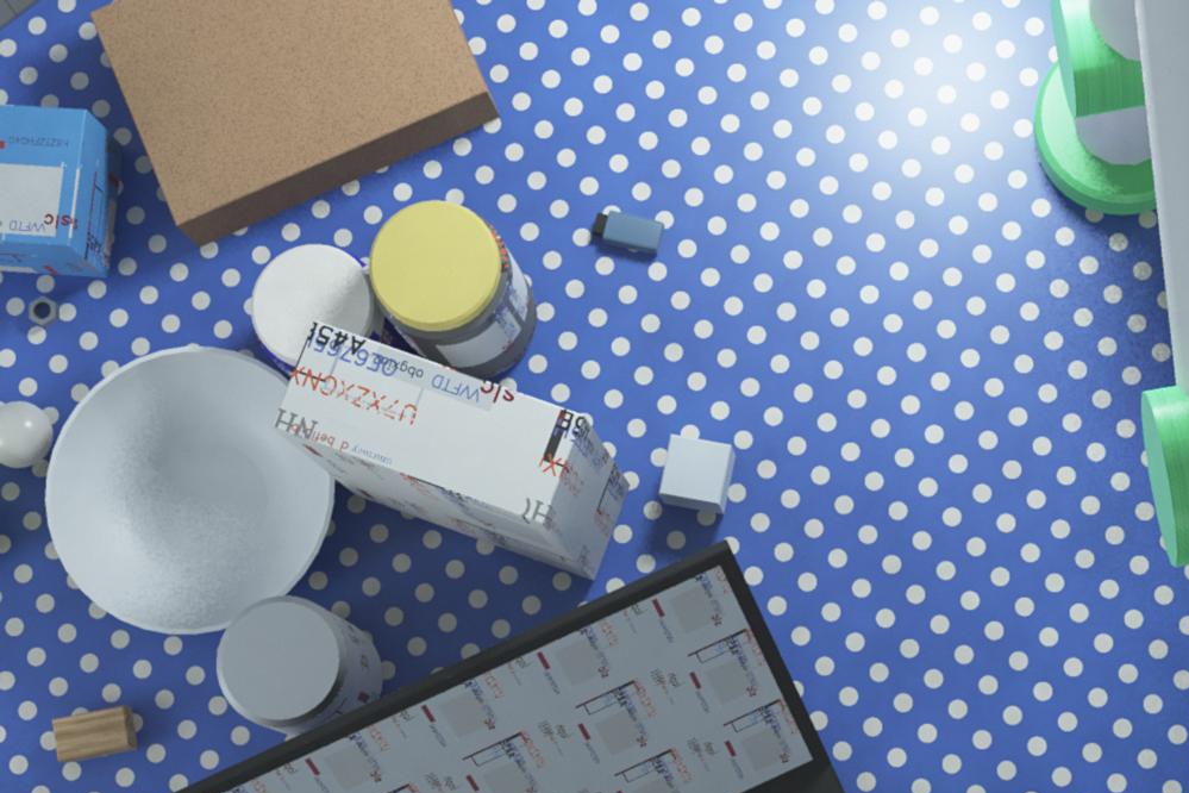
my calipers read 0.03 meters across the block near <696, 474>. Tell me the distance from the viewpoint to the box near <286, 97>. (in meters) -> 1.3 meters
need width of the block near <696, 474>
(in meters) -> 0.03 meters
